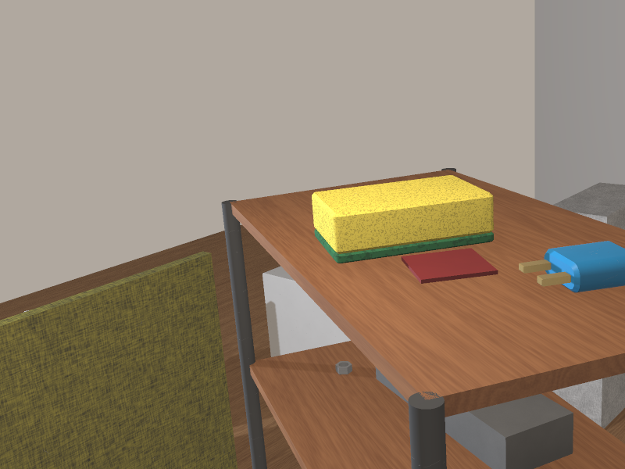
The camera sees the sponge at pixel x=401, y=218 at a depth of 47 centimetres.
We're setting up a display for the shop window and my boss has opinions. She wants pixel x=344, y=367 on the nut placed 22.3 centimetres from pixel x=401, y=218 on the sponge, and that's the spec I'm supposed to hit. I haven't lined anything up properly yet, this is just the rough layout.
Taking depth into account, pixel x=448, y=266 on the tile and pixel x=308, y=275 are 8.3 centimetres apart.
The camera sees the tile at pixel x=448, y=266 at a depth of 44.2 centimetres.
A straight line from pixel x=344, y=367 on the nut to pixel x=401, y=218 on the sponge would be 23 centimetres long.
